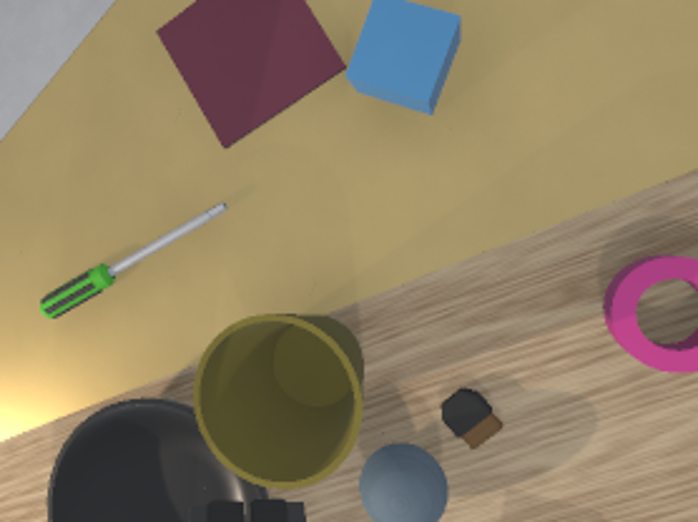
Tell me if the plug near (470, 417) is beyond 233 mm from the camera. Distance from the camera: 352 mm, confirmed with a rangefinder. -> Yes
